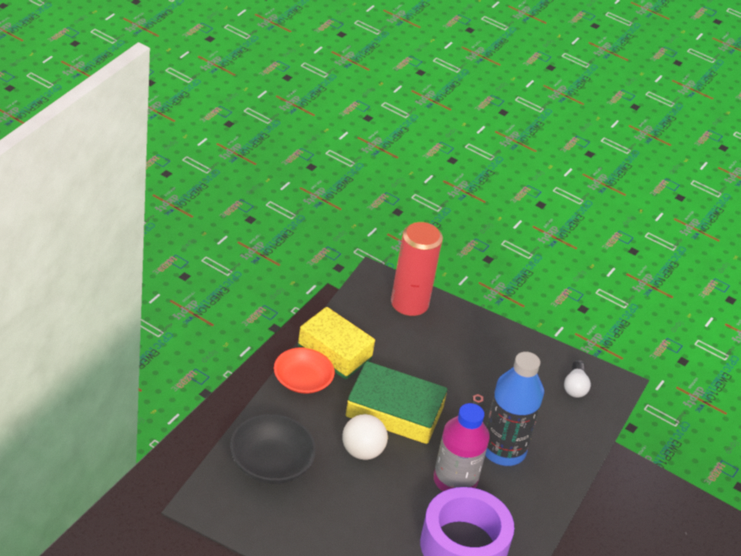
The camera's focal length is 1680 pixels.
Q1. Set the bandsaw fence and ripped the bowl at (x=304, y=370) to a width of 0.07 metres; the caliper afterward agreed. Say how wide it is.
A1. 0.07 metres

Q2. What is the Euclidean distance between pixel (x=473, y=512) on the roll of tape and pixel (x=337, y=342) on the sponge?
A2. 0.27 metres

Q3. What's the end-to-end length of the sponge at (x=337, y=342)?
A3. 0.08 metres

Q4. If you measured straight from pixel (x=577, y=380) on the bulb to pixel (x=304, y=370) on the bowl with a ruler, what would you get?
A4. 0.32 metres

